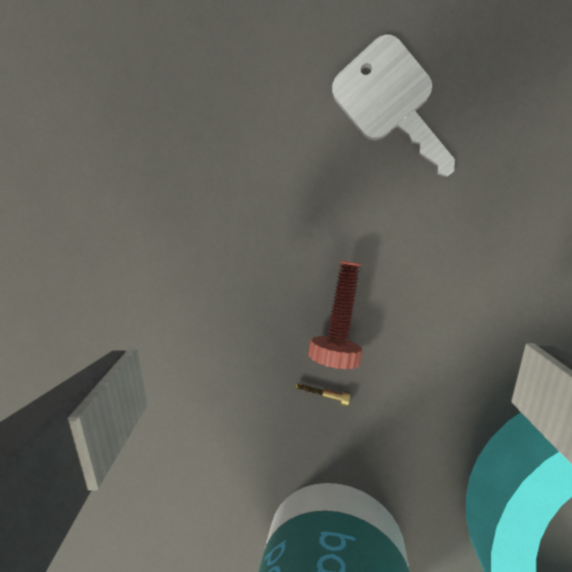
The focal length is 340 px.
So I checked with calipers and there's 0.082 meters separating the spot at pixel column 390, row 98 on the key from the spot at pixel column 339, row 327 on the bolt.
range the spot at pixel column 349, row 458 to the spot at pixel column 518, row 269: 0.096 meters
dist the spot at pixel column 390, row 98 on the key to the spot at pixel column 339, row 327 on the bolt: 0.082 meters
